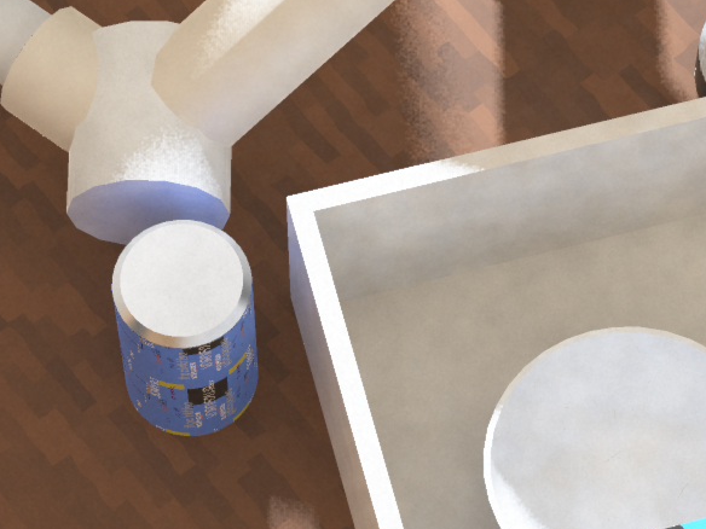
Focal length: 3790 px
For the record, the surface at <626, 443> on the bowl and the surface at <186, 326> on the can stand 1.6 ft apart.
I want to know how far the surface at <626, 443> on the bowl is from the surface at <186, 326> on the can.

1.6 ft.

